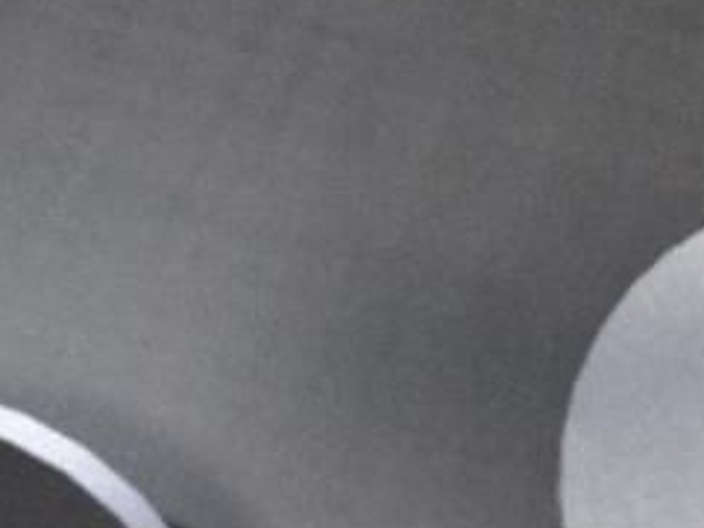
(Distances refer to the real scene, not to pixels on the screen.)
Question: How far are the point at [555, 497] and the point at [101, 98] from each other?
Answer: 9 cm

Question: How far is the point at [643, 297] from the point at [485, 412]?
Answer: 3 cm

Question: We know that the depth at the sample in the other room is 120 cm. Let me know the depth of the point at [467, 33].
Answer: 16 cm

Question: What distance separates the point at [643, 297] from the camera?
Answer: 14 cm

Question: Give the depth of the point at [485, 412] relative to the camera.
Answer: 13 cm

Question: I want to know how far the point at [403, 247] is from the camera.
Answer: 14 cm

